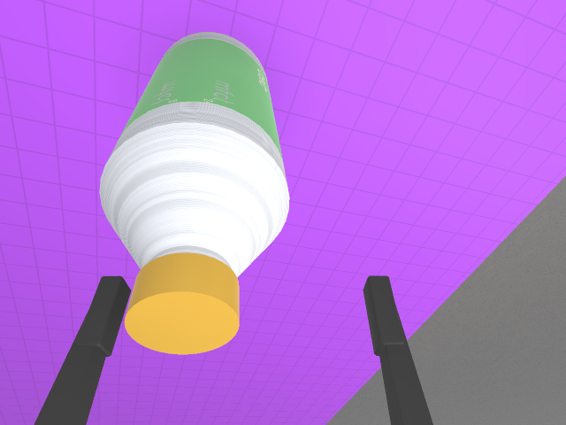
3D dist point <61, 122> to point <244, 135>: 6.8 in
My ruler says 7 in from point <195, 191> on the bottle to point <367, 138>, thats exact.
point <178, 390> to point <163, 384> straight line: 1.1 in
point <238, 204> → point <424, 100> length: 7.3 in
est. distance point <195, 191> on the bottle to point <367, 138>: 7 in
